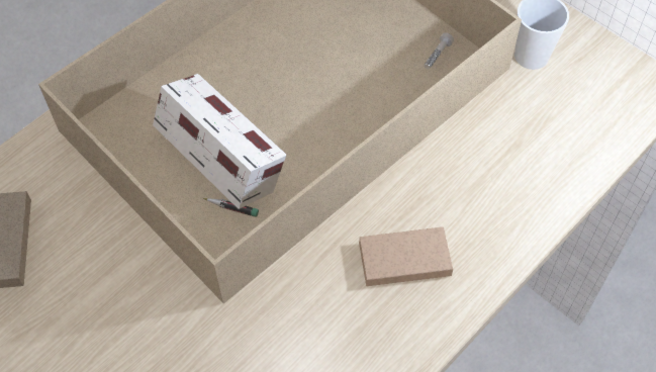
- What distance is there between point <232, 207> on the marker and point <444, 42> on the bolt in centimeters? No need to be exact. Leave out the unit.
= 45
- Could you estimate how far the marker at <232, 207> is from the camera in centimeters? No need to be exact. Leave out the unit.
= 139
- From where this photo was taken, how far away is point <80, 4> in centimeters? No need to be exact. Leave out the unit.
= 286
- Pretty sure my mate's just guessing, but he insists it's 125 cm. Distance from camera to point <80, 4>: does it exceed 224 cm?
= yes
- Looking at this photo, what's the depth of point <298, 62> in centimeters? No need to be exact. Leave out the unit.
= 154
